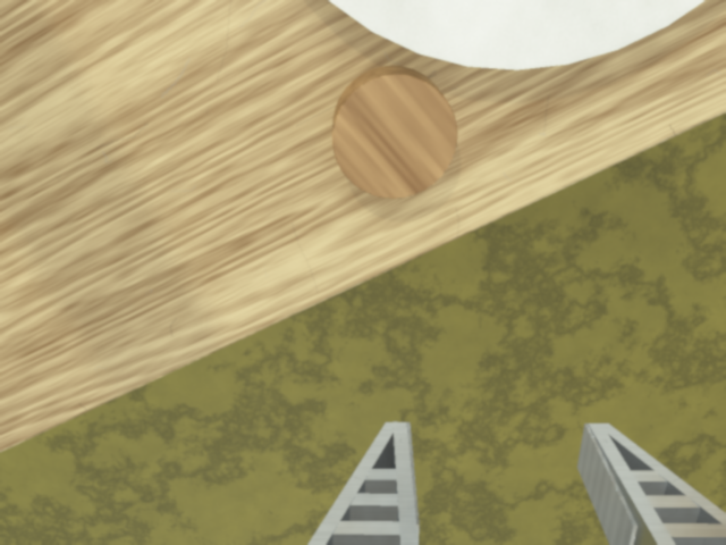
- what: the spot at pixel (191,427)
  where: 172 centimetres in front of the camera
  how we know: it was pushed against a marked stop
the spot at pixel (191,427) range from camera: 172 centimetres
